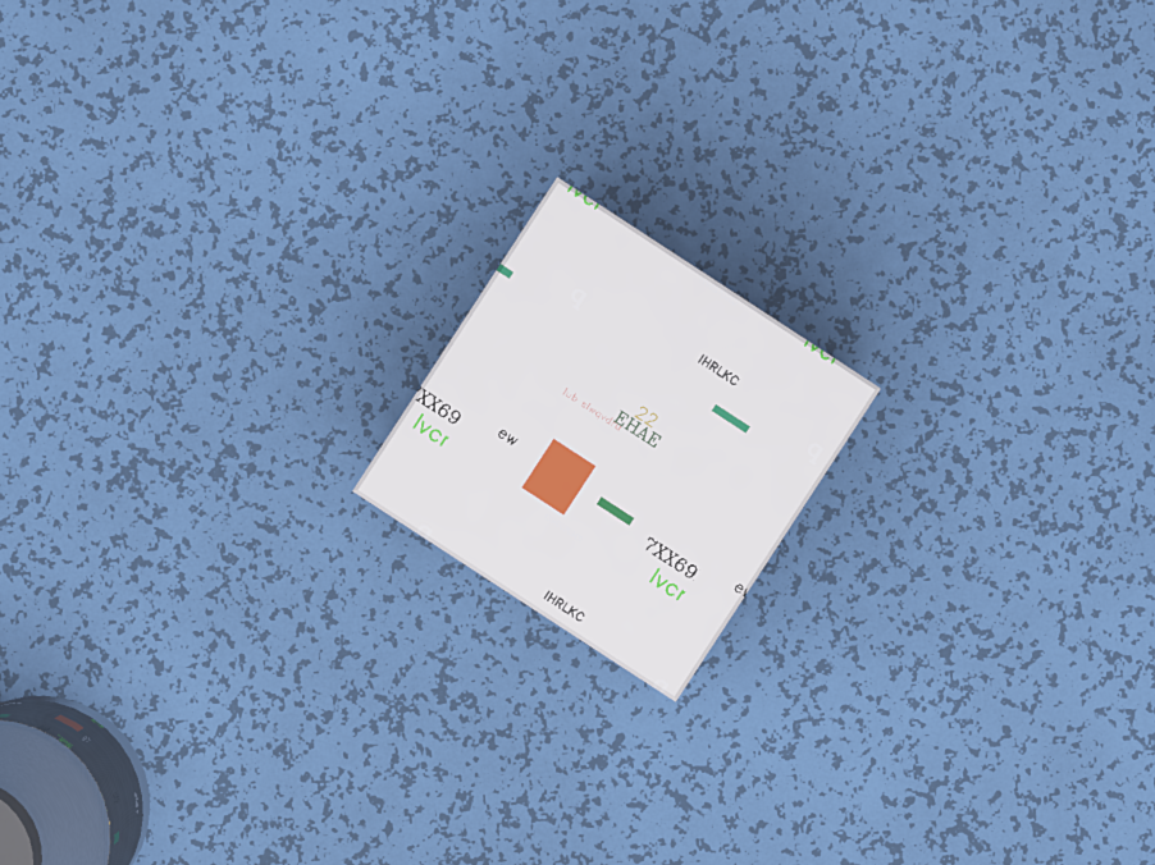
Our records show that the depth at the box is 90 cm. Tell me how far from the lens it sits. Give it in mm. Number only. 900
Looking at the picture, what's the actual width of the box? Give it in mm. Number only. 73
